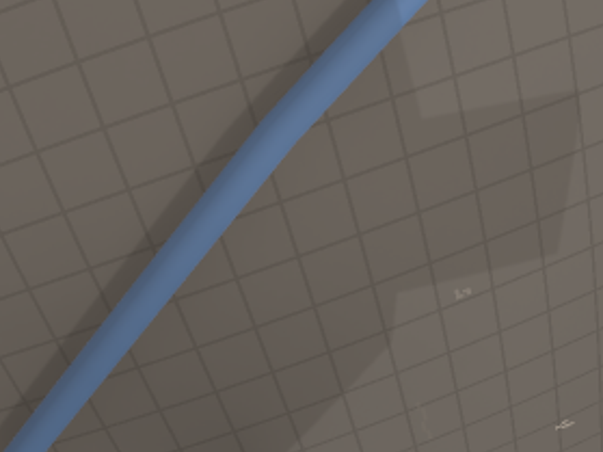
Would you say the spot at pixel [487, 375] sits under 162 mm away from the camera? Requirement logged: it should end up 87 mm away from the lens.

yes

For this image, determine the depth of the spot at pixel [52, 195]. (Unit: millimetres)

About 90 mm from the camera.

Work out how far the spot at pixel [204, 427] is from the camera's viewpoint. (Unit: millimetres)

Roughly 112 mm.

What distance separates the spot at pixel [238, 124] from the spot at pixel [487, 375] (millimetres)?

Straight line: 57 mm.

